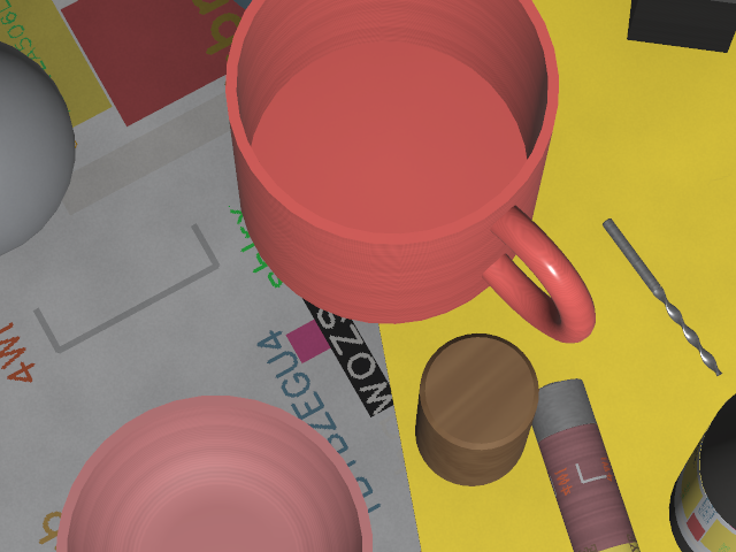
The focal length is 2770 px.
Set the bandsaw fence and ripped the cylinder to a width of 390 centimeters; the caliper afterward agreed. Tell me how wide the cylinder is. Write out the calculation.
390 centimeters can't be right, so I'll go by the picture.
Distance from the camera ≈ 76.1 cm
Edges: (419, 395), (532, 423)
Size in pixels = sqrt((532 - 419)^2 + (423 - 395)^2) = 116 px
Physical size = distance from the camera * size in pixels / focal length = 76.1 * 116 / 2770 = 3.2 cm
